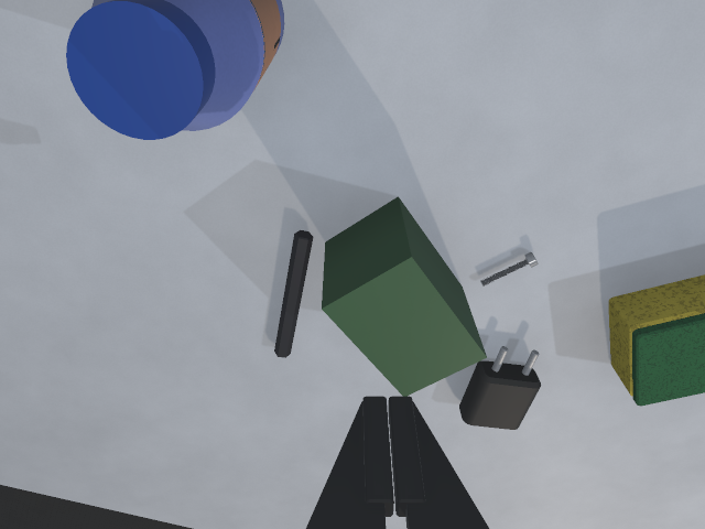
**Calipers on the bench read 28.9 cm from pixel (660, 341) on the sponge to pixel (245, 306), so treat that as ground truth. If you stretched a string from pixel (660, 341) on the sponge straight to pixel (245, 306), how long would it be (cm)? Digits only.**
28.9

